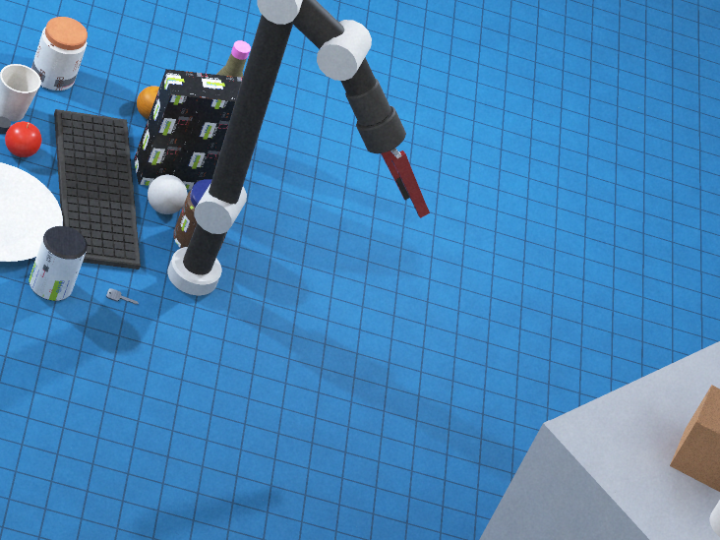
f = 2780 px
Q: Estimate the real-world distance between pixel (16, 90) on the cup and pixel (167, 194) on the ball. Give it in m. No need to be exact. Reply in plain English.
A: Around 0.3 metres.
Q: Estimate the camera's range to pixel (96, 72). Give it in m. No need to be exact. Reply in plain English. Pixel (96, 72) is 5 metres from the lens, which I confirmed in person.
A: Depth: 5 metres.
